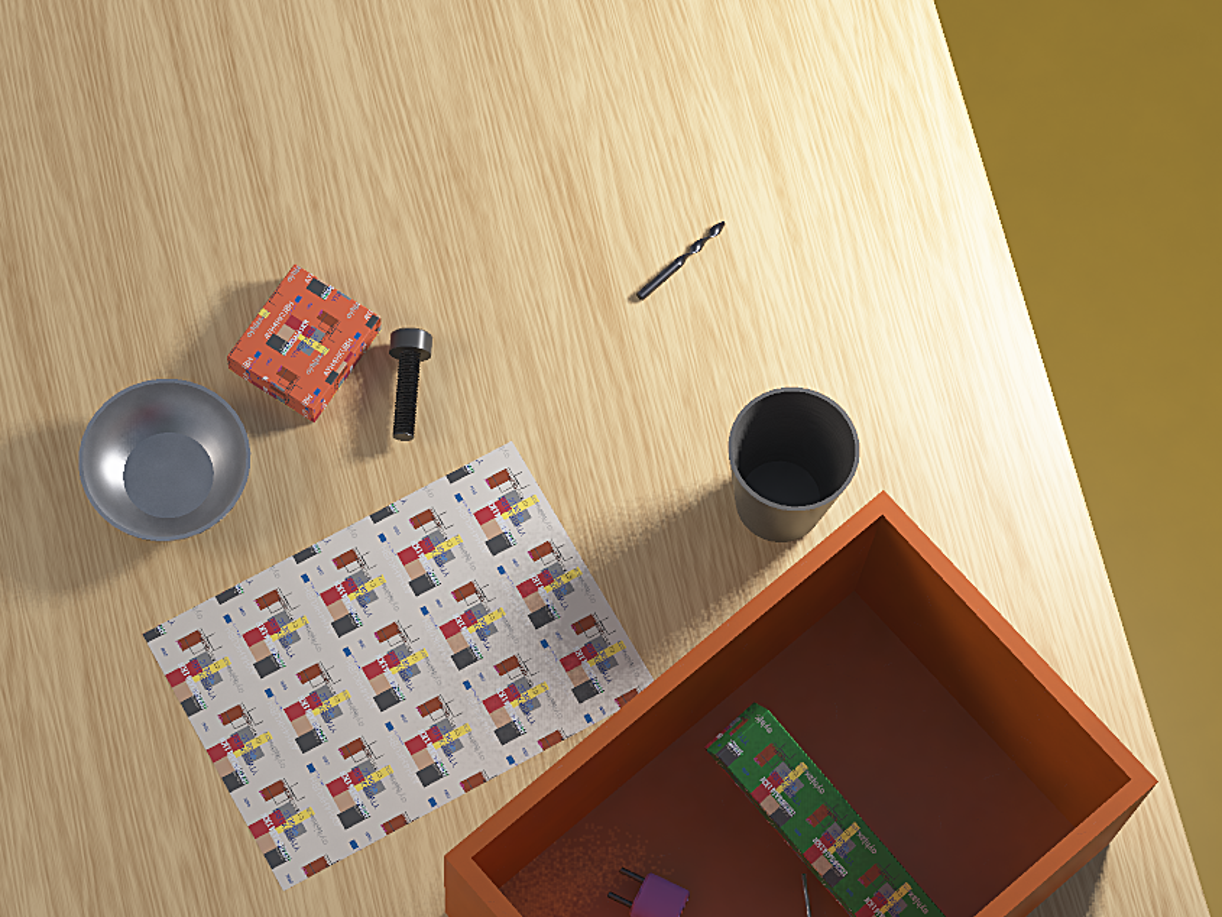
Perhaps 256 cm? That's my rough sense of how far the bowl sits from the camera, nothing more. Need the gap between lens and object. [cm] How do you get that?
Real span ≈ 12.0 cm
Opposite edges: (78, 459), (249, 459)
Apparent span = 249 - 78 = 171 px
Focal length ≈ 3440 px
Depth = focal length * real span / apparent span = 3440 * 12.0 / 171 = 241.4 cm
